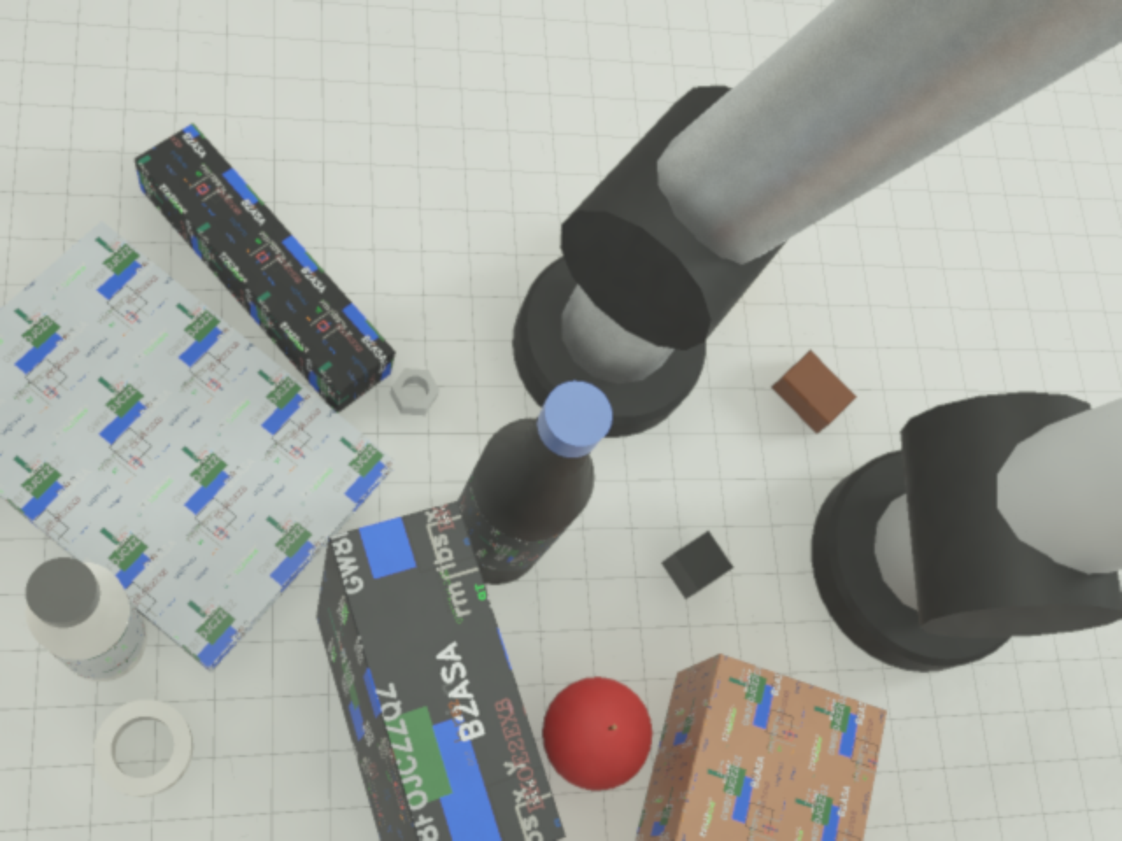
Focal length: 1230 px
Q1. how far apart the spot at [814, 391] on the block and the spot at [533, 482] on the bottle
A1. It's about 11.3 in.

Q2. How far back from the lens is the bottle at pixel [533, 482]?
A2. Roughly 23.1 in from the viewpoint.

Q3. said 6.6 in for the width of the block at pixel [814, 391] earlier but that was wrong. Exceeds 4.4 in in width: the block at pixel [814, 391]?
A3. No

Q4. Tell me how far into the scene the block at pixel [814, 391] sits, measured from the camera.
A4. 31.8 in or so.

